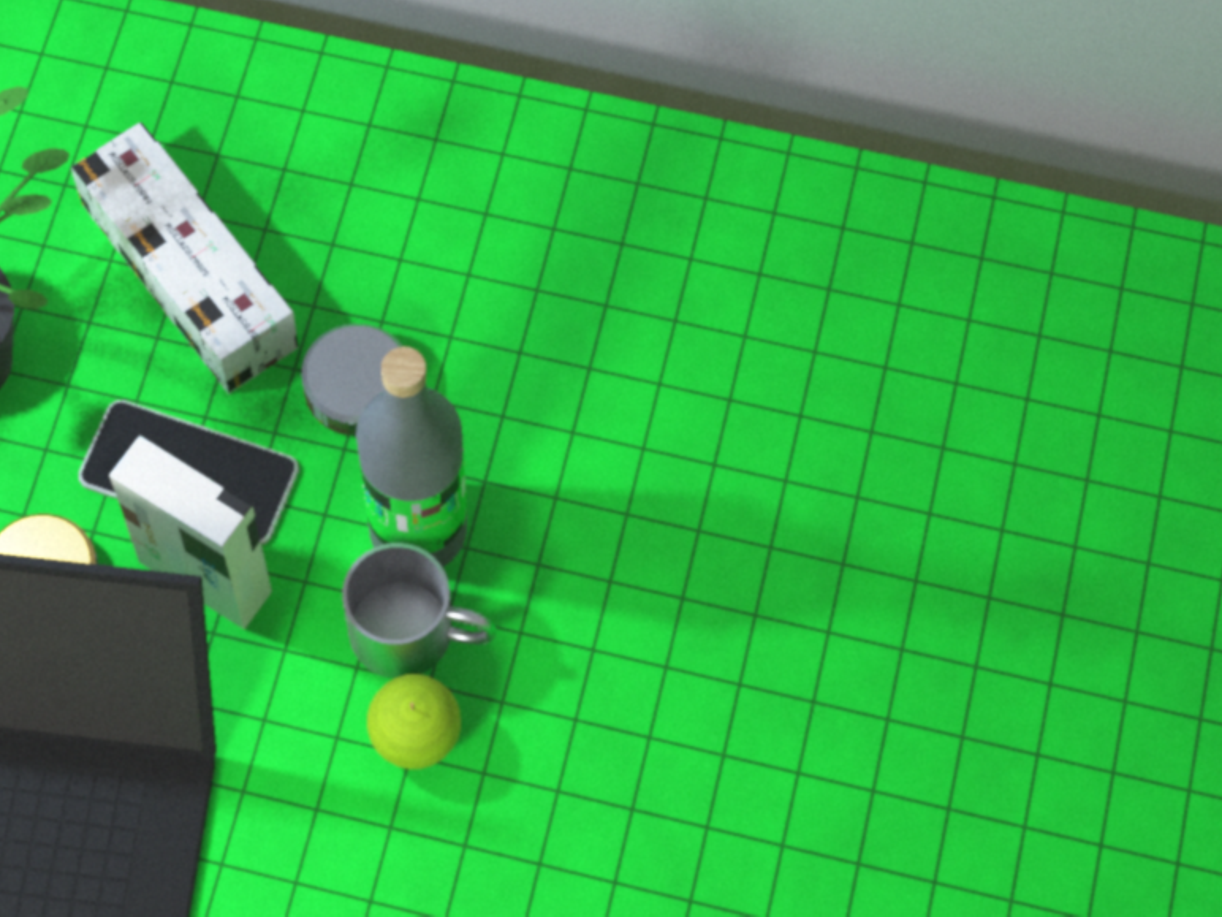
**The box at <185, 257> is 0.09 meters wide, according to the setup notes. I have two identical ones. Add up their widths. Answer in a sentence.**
It works out to 0.18 meters.

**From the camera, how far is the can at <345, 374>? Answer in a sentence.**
That's 2.66 meters.

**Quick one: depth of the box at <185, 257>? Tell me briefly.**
Depth: 2.67 meters.

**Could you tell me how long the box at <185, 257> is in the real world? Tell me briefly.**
0.25 meters.

